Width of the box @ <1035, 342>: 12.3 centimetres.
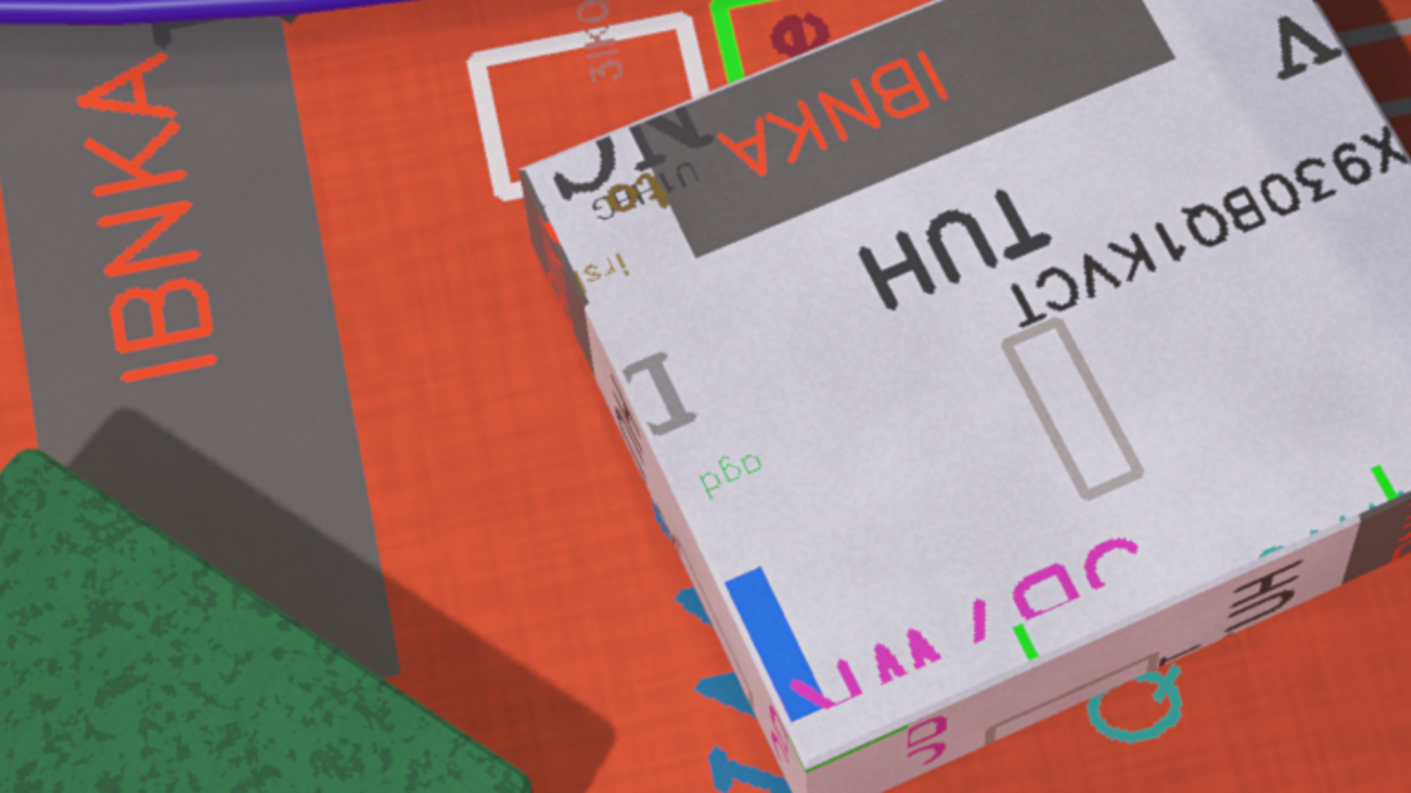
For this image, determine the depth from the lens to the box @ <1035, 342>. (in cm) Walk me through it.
True span = 12.3 cm, as given
Opposite edges: (655, 501), (1410, 160)
Span in pixels = sqrt((1410 - 655)^2 + (501 - 160)^2) = 828 px
Focal length ≈ 3890 px
Distance = focal length * true span / span in pixels = 3890 * 12.3 / 828 = 57.8 cm
